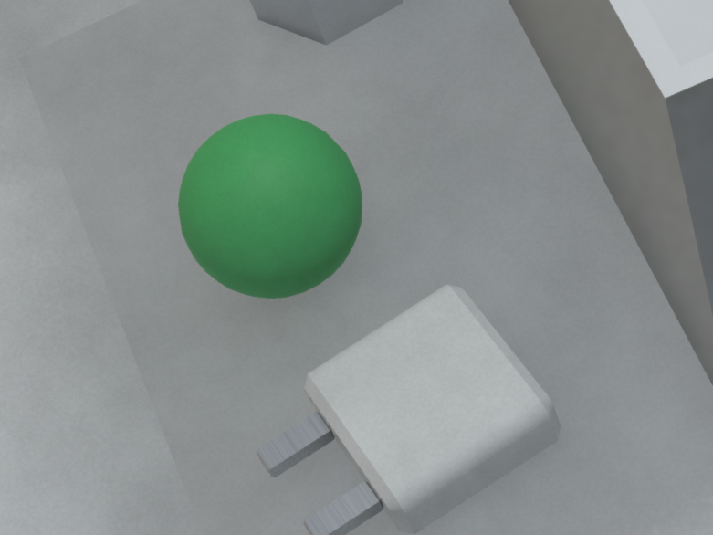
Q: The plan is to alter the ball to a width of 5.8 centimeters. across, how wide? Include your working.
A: Depth ≈ 51.4 cm
Endpoints: (178, 206), (361, 206)
Span in pixels = 361 - 178 = 183 px
Focal length ≈ 2250 px
Real span = depth * span in pixels / focal length = 51.4 * 183 / 2250 = 4.2 cm
